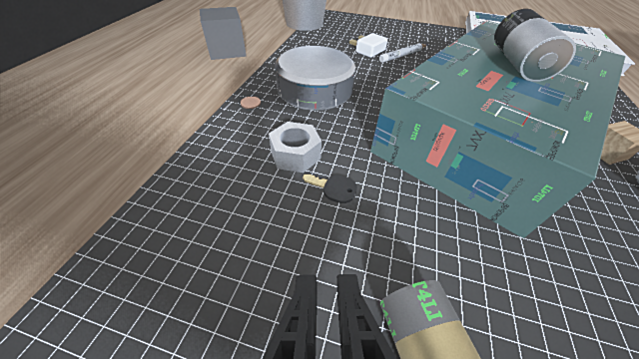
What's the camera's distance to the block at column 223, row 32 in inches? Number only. 13.1
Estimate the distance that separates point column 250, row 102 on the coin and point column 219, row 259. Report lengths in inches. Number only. 6.9
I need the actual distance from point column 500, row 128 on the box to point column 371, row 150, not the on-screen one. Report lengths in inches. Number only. 3.8
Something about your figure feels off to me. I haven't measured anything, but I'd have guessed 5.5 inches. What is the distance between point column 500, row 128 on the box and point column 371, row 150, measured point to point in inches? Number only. 3.8
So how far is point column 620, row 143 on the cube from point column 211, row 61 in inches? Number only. 17.2
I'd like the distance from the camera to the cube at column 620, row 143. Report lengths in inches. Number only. 9.1
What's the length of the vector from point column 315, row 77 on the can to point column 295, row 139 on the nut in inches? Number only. 2.7
